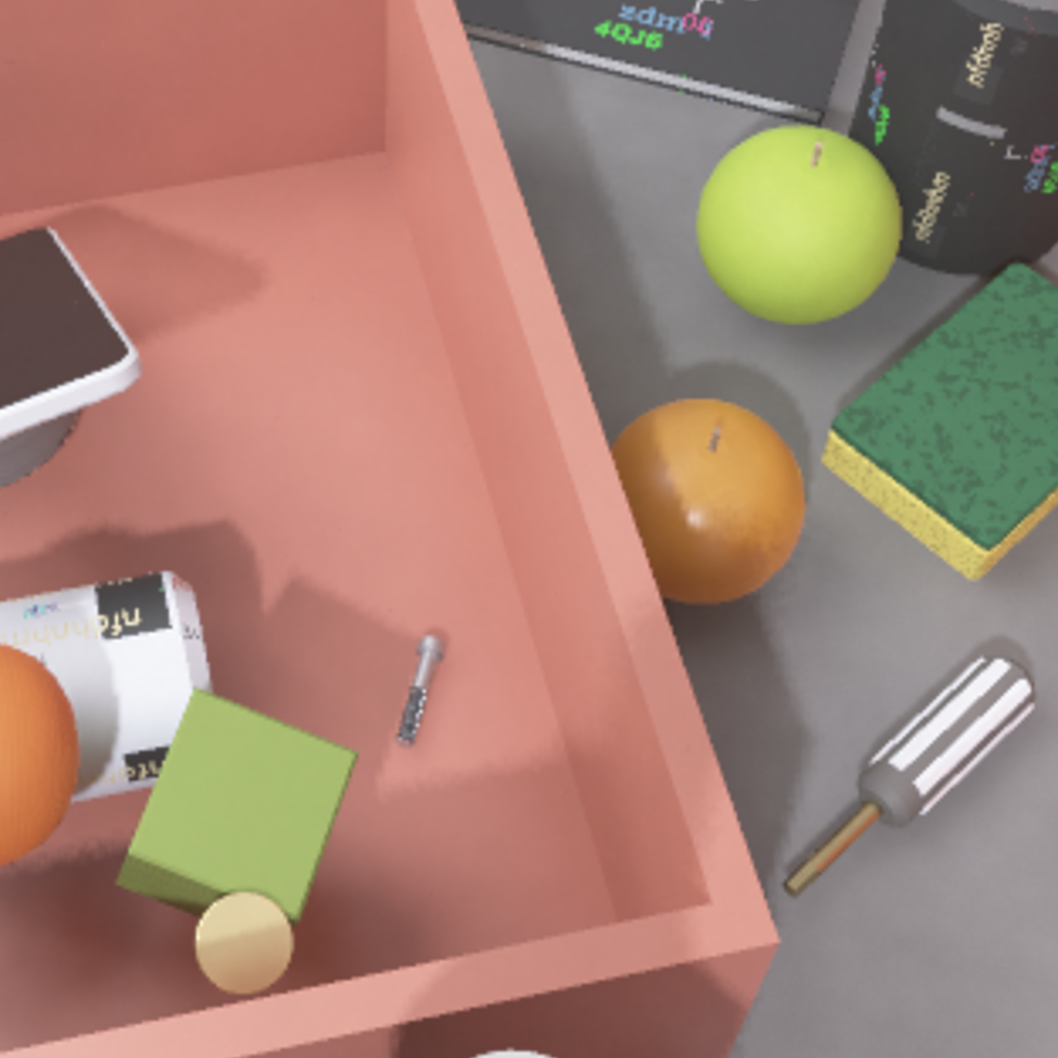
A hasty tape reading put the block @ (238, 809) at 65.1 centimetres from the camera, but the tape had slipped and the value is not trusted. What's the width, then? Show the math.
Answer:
Depth ≈ 55.1 cm
Endpoints: (157, 786), (324, 853)
Span in the image = √((324 - 157)² + (853 - 786)²) = 180 px
Focal length ≈ 2070 px
True span = depth × span in the image / focal length = 55.1 × 180 / 2070 = 4.8 cm
